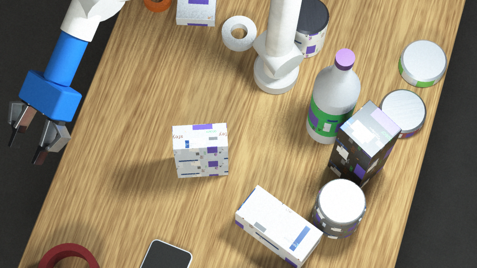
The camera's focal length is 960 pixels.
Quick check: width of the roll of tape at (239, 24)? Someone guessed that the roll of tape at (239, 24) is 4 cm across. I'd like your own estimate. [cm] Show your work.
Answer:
Depth ≈ 177.8 cm
Endpoints: (221, 33), (256, 33)
Span in pixels = 256 - 221 = 35 px
Real span = depth × span in pixels / focal length = 177.8 × 35 / 960 = 6.5 cm
